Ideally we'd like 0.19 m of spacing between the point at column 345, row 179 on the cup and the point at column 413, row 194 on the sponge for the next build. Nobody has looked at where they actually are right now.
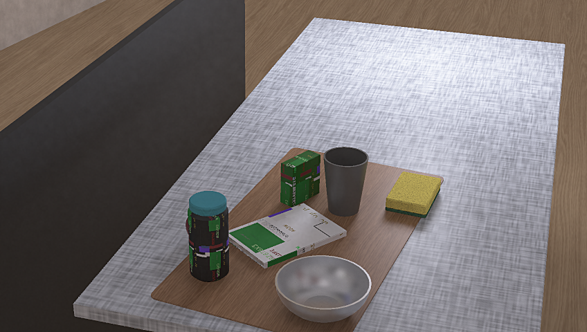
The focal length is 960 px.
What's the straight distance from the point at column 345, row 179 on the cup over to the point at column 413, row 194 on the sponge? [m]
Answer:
0.15 metres
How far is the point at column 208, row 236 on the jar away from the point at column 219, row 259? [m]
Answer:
0.05 metres
